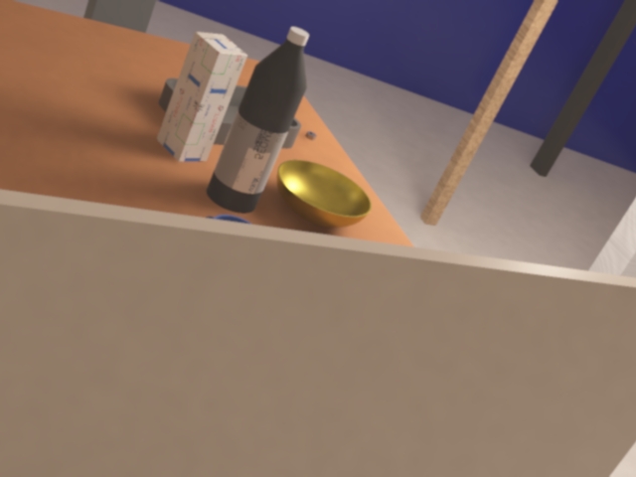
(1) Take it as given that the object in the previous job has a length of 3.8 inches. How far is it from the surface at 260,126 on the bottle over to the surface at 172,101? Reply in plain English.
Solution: Straight-line distance, the surface at 260,126 on the bottle to the surface at 172,101: 8.8 inches.
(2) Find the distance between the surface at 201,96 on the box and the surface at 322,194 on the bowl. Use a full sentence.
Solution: From the surface at 201,96 on the box to the surface at 322,194 on the bowl it is 11.6 inches.
